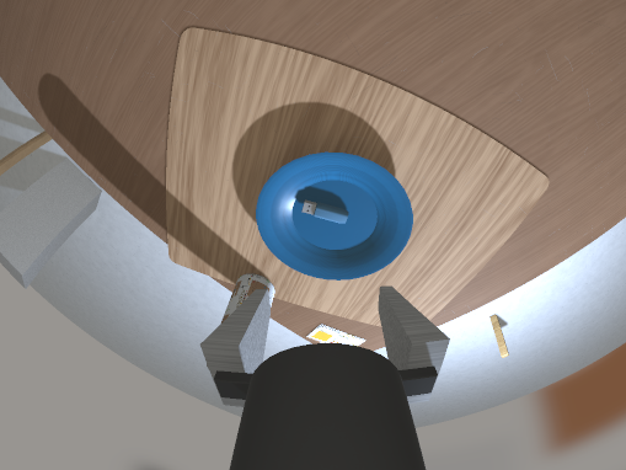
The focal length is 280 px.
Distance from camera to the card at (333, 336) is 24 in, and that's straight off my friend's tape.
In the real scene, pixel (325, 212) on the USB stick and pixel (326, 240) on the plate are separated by 2.5 in, point to point.
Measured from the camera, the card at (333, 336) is 24 in away.
